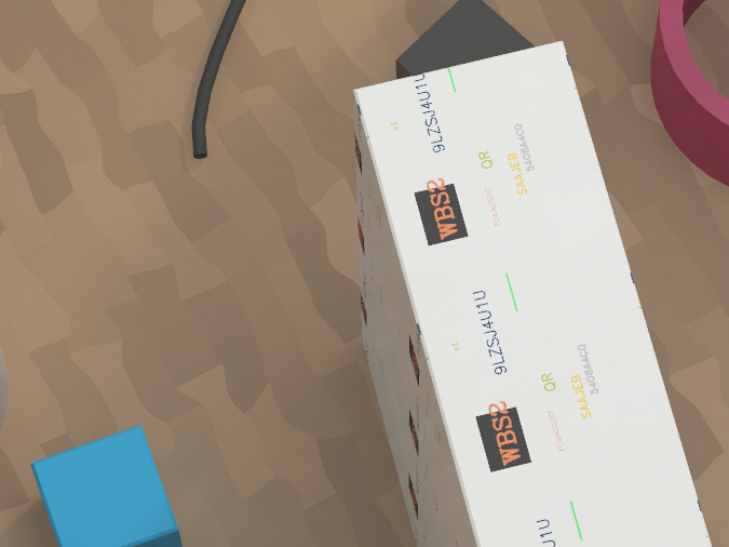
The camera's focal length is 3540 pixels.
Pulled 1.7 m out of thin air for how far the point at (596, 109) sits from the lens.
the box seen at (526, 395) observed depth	0.941 m
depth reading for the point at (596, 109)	1.199 m
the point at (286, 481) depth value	1.155 m
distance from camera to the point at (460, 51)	1.168 m
